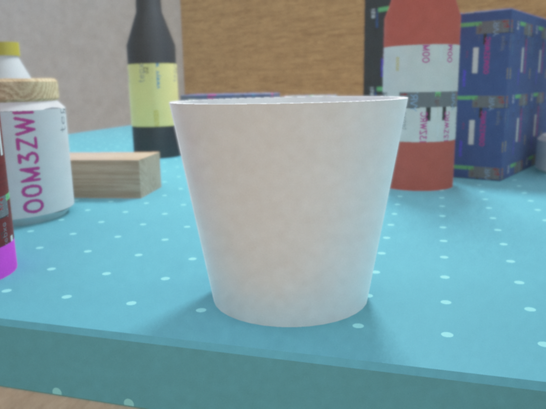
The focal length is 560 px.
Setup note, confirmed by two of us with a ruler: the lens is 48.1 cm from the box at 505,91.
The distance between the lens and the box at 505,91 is 48.1 cm.
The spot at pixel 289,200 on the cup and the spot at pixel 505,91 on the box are 36.2 cm apart.
